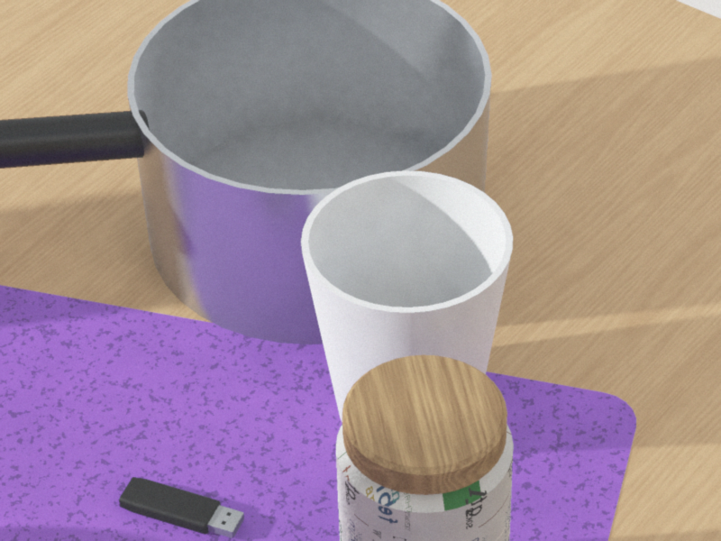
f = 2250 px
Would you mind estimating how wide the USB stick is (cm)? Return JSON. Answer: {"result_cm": 1.6}
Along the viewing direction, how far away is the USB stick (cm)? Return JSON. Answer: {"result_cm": 97}
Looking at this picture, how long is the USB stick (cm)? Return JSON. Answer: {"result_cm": 5.5}
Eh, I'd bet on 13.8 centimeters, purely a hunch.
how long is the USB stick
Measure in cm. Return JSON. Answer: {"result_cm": 5.5}
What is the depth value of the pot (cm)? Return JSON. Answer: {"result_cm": 116.3}
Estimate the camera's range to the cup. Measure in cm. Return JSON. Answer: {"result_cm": 100.9}
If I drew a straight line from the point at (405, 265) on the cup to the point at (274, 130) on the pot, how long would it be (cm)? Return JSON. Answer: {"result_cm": 18.1}
